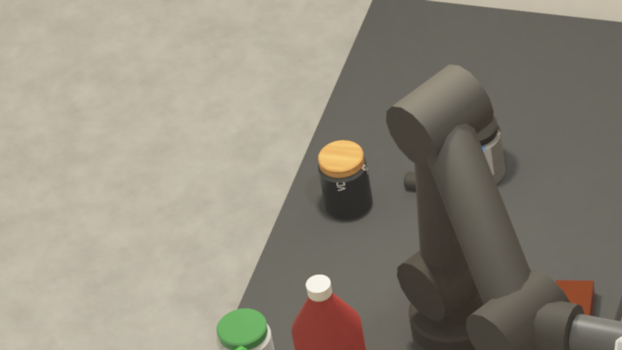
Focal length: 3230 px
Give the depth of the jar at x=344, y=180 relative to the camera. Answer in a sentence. Seen from the camera, the jar at x=344, y=180 lies at a depth of 442 cm.
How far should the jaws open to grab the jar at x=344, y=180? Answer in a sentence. In reality, the jar at x=344, y=180 is 7 cm wide.
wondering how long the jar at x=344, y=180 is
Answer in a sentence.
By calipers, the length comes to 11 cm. Along its longest axis, the jar at x=344, y=180 measures 11 cm.
